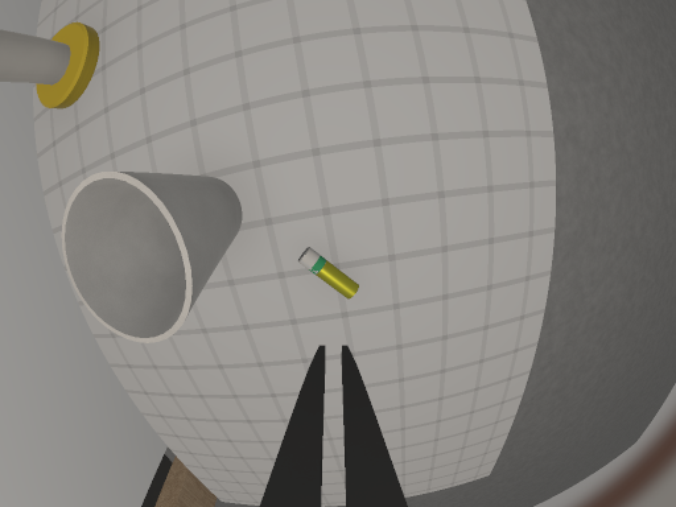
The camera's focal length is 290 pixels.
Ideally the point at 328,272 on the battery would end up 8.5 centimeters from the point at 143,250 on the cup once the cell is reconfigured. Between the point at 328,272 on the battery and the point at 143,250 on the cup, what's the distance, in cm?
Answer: About 13.5 centimetres.
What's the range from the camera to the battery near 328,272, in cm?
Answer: Somewhere near 21.4 centimetres.
